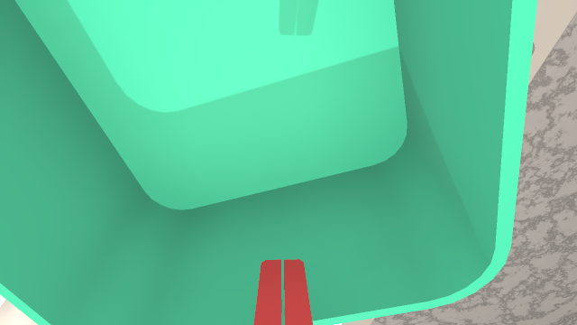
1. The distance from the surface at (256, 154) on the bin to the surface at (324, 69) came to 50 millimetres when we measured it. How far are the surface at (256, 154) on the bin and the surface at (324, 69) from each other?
50 millimetres
